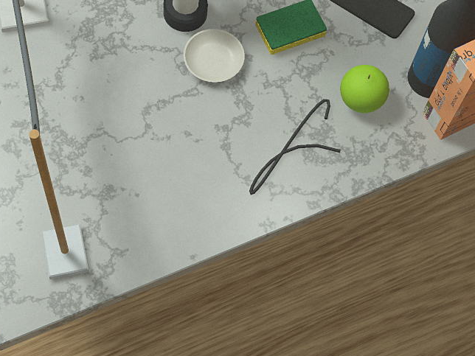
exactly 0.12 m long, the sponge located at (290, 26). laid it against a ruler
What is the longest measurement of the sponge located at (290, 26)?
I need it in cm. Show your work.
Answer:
Physical span = 12.0 cm, as given
There's nothing to calculate: the length is 12.0 cm.
